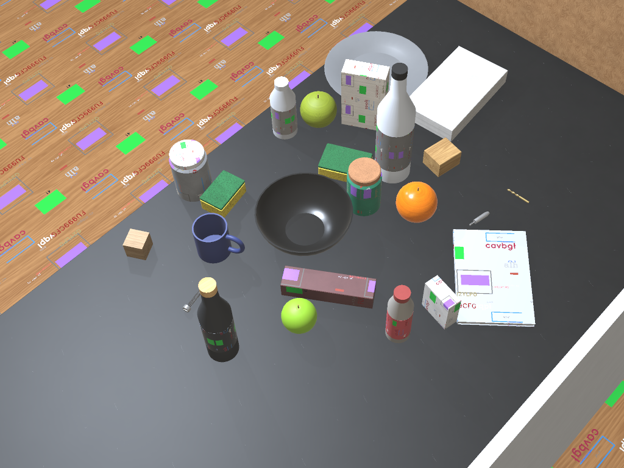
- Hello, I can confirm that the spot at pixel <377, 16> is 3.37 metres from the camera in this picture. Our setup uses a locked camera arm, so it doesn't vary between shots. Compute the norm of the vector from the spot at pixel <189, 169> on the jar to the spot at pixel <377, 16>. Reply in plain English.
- Going straight from the spot at pixel <189, 169> on the jar to the spot at pixel <377, 16> covers 1.78 metres.
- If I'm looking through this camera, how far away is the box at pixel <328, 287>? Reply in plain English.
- In camera coordinates, the box at pixel <328, 287> has a depth of 1.74 metres.
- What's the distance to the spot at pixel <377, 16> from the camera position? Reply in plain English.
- The camera sees the spot at pixel <377, 16> at a depth of 3.37 metres.
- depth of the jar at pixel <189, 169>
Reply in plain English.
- The jar at pixel <189, 169> is at a depth of 1.83 metres.
